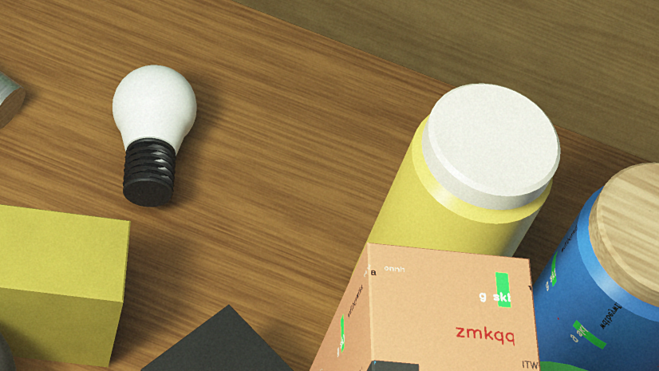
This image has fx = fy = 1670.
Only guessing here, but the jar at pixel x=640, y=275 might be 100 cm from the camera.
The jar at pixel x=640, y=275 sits 76.1 cm from the camera.
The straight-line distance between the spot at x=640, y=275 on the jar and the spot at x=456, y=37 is 121.4 cm.
